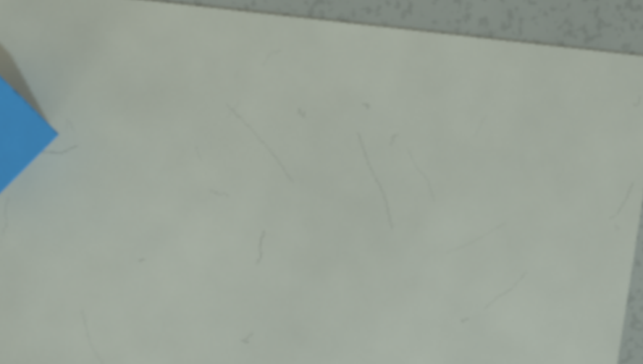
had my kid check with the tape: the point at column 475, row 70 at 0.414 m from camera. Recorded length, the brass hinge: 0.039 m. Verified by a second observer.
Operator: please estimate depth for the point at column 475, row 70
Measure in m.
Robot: 0.414
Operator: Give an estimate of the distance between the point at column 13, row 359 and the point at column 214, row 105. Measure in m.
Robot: 0.104
